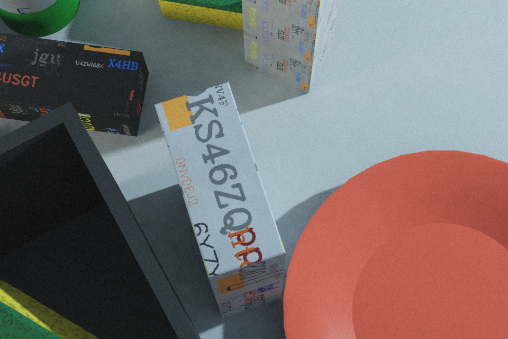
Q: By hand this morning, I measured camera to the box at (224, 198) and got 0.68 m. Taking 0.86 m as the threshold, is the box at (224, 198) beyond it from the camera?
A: No.
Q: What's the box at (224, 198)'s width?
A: 0.053 m.
